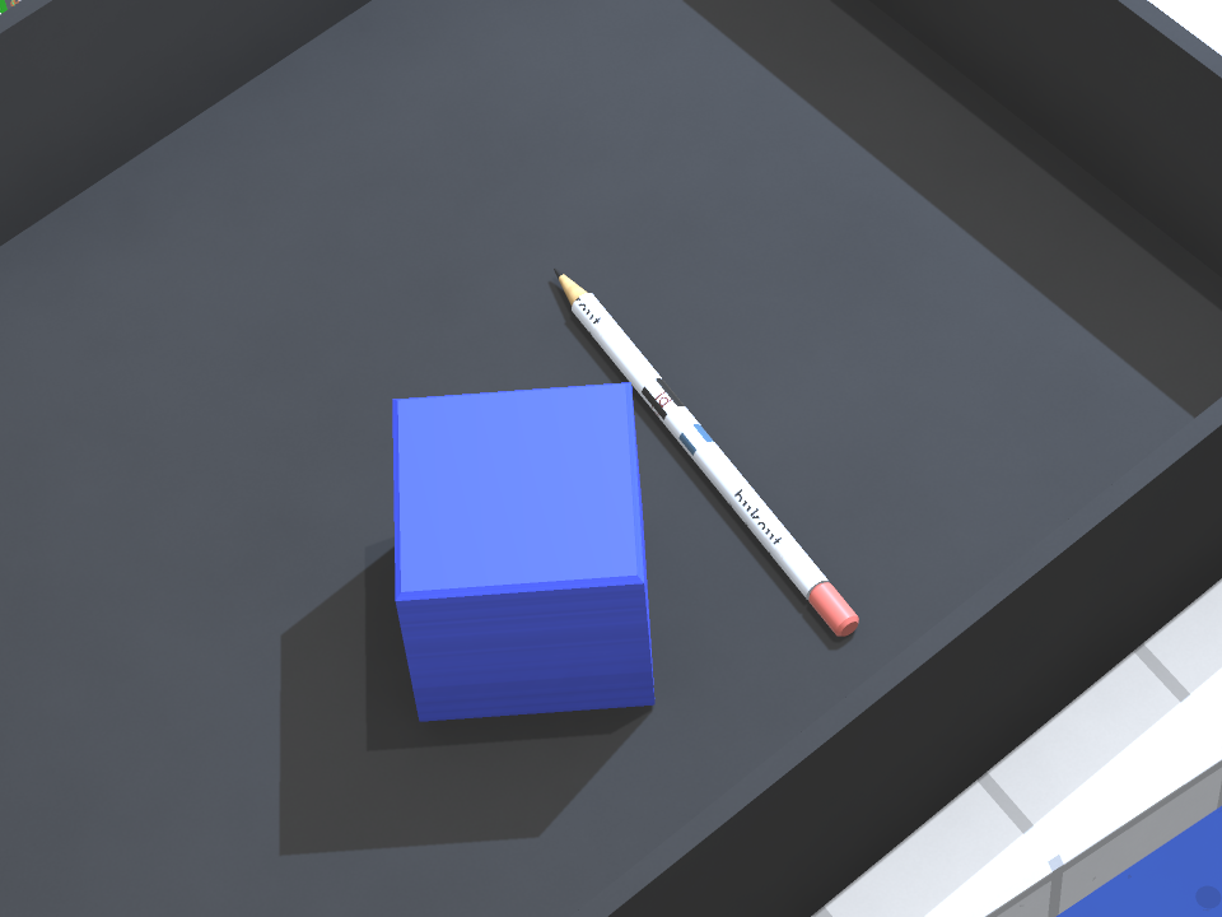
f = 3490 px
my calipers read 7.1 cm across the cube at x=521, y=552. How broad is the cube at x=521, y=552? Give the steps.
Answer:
Actual size = 7.1 cm (given)
No estimate is needed, so the answer is 7.1 cm.
